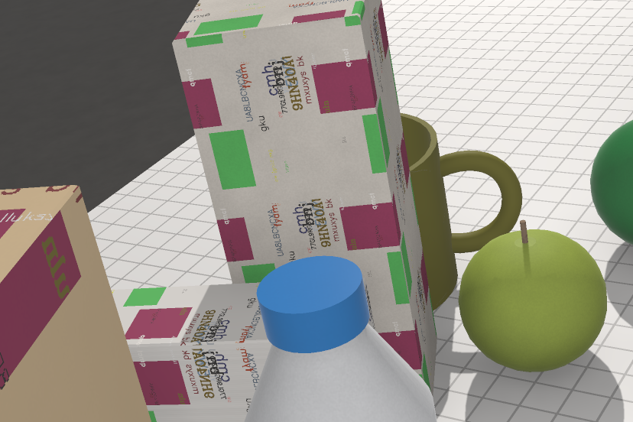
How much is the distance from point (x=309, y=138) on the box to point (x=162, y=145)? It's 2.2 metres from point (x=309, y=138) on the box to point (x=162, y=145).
2.2 metres.
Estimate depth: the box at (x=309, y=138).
0.425 metres.
